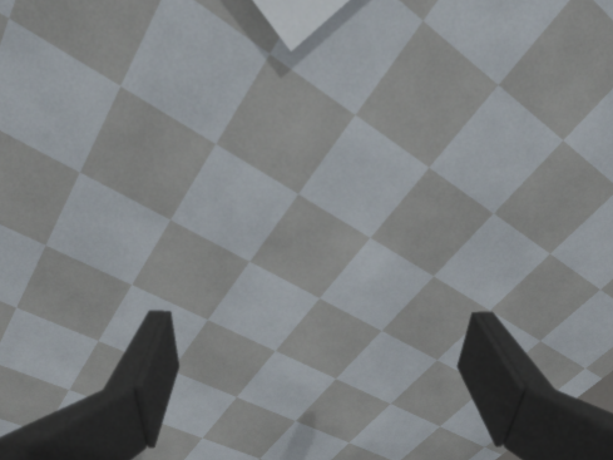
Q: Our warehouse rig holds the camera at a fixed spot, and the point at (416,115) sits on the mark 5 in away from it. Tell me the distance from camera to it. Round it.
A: 5 in.
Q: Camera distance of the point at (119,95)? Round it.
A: 5 in.
